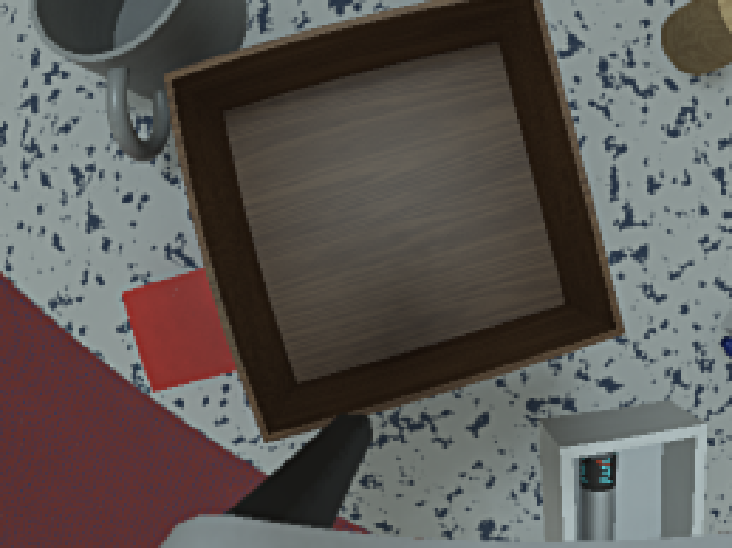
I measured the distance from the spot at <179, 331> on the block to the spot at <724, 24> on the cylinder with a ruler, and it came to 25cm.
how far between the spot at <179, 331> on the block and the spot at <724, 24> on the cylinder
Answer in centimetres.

25cm.

